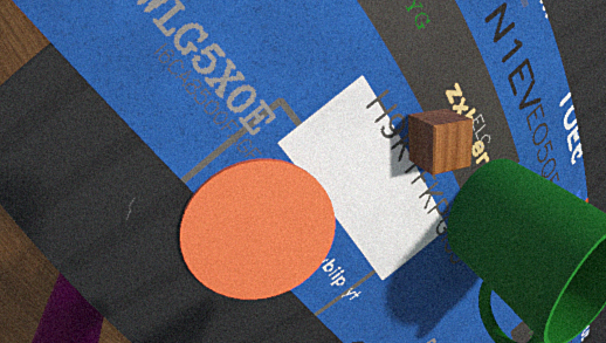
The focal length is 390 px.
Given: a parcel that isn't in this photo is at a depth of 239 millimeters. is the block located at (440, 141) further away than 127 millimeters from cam Yes
